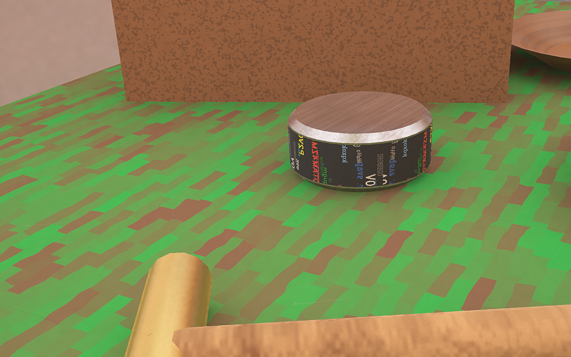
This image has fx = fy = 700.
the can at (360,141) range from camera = 37.6 centimeters
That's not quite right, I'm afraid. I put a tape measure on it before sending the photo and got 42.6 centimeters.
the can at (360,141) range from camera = 42.6 centimeters
